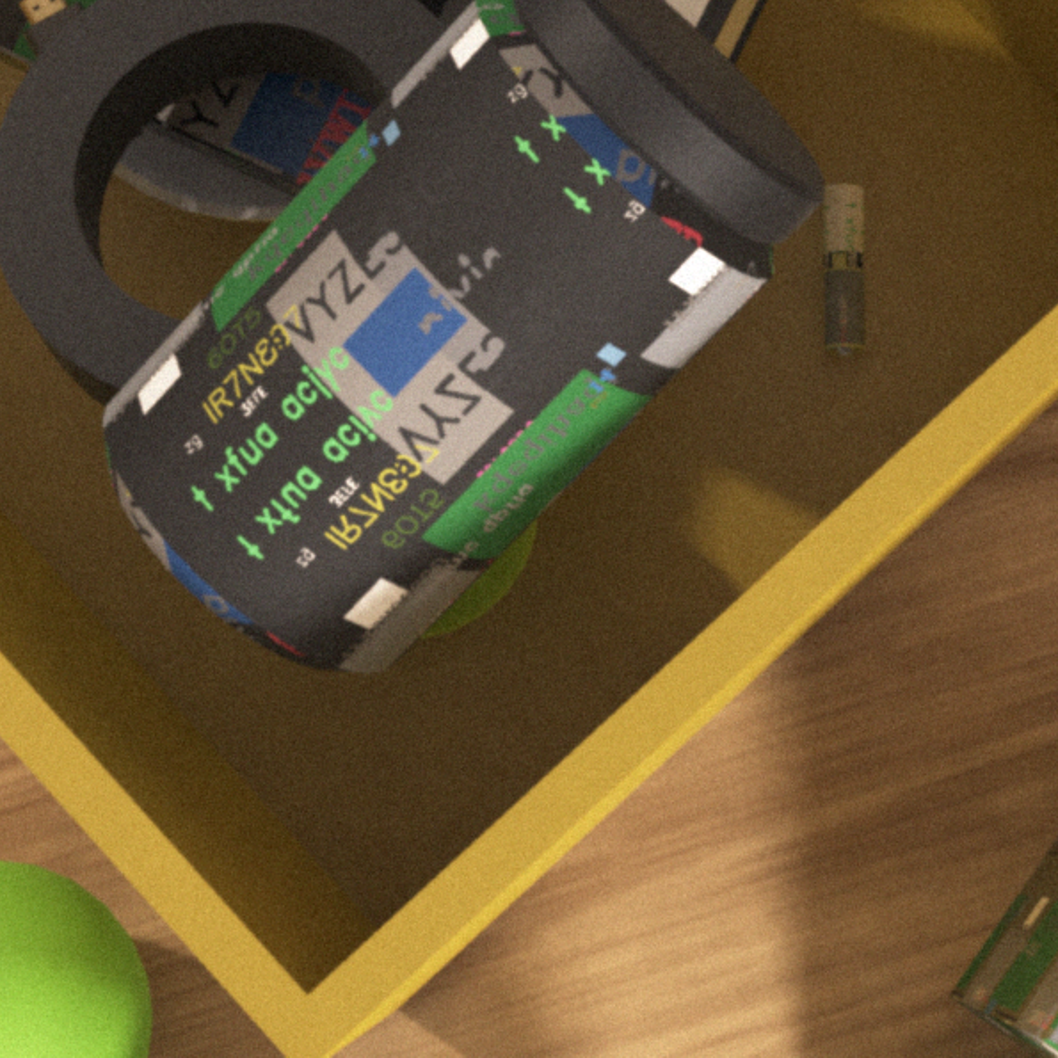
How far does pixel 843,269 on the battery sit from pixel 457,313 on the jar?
Straight line: 23.6 cm.
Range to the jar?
Maybe 55.1 cm.
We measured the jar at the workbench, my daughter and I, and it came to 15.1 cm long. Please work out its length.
I'll go with the given 15.1 cm.
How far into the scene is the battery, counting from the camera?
That's 76.8 cm.
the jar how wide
7.7 cm wide.
